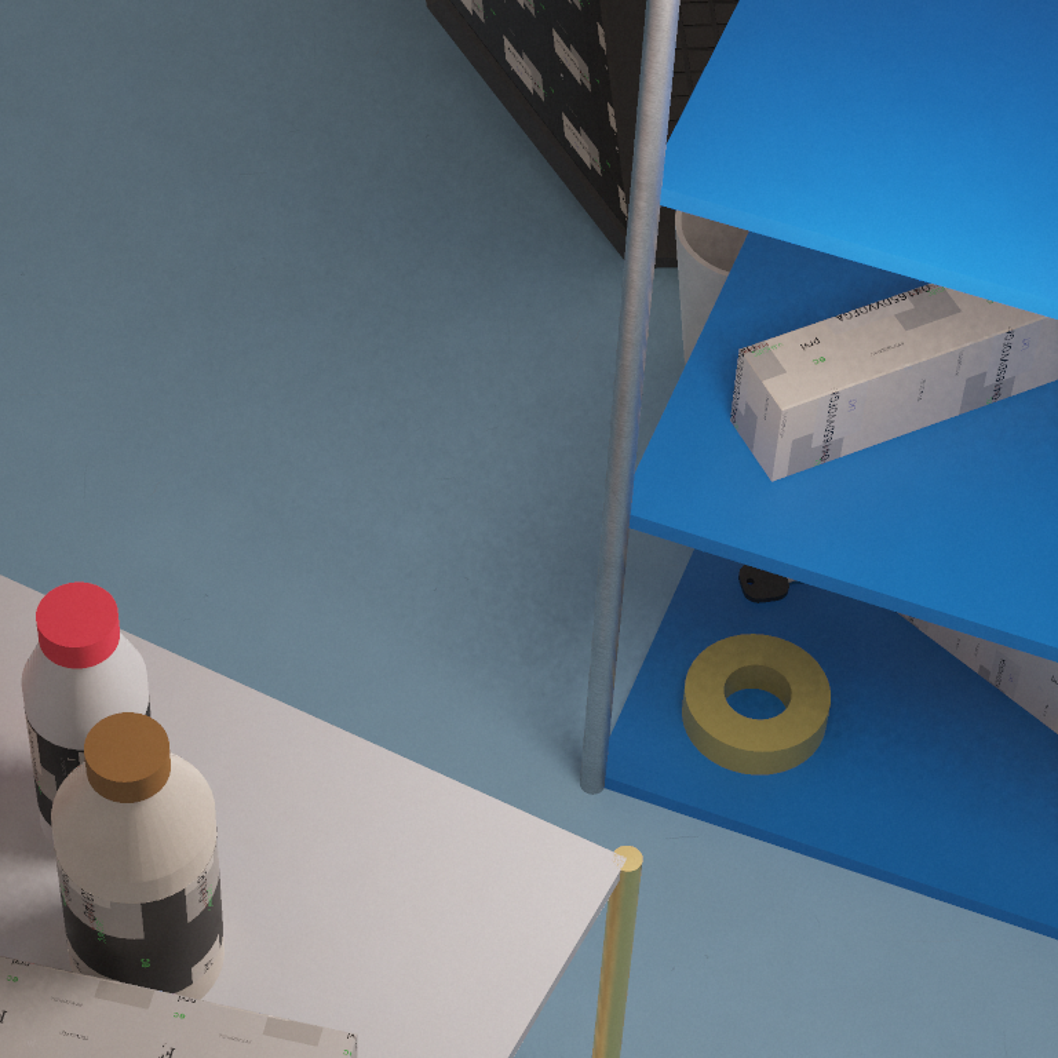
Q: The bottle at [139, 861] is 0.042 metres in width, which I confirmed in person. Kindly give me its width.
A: 0.042 metres
